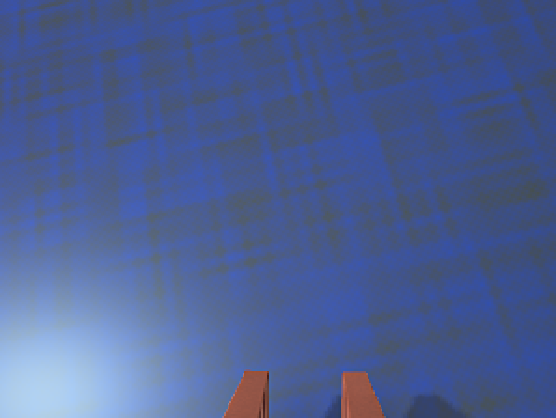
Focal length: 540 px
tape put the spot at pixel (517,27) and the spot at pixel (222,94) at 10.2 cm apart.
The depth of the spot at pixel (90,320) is 16.3 cm.
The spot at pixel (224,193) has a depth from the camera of 17.5 cm.
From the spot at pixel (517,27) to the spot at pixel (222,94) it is 10.2 cm.
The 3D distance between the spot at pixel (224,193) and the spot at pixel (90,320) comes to 5.6 cm.
